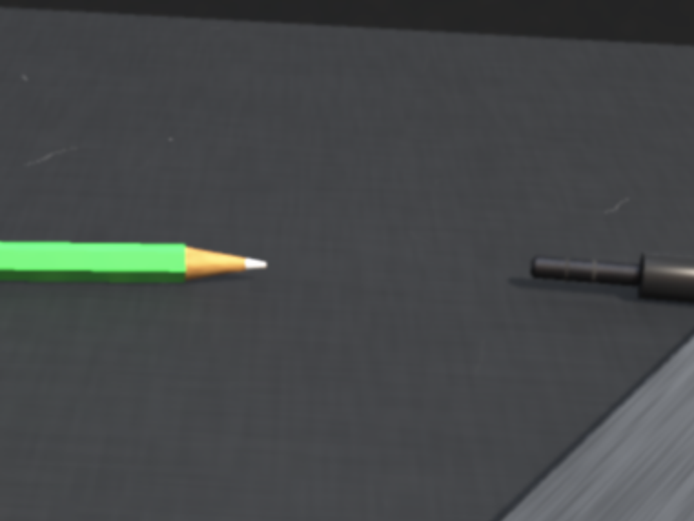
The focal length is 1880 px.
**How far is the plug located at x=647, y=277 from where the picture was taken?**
51.8cm

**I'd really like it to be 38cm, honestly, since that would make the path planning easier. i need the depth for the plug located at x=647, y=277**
51.8cm

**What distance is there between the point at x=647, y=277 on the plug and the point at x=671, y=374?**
7cm

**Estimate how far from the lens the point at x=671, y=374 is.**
45.2cm

